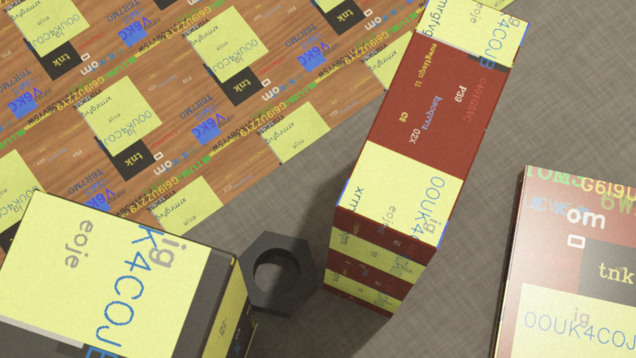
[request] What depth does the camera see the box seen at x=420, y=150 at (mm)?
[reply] 346 mm
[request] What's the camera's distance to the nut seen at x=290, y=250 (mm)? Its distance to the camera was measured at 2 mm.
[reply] About 494 mm, going by the photo. Is 2 mm a typo?
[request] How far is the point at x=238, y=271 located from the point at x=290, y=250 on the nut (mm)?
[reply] 146 mm
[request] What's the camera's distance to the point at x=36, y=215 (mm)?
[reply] 329 mm
